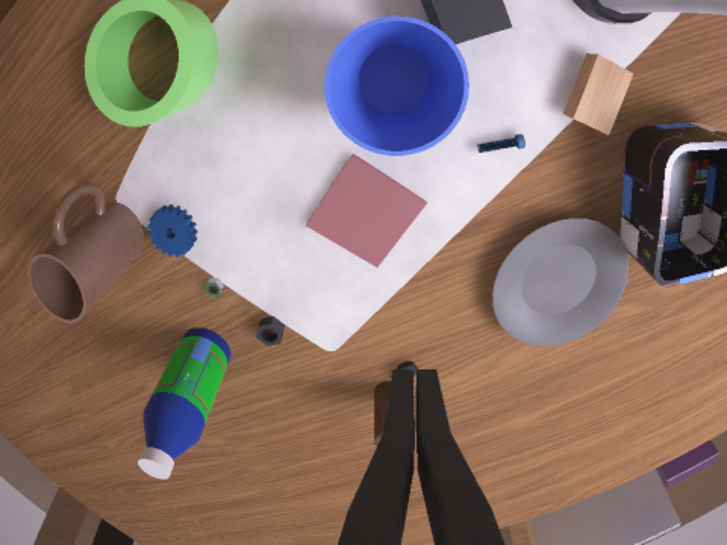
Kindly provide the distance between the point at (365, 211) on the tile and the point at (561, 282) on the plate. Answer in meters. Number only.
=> 0.204
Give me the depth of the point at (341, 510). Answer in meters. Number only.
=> 0.613
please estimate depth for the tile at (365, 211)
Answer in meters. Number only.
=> 0.345
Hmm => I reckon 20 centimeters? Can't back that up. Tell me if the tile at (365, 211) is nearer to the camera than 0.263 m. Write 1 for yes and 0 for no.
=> 0
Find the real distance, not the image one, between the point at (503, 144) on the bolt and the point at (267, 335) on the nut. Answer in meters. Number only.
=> 0.289
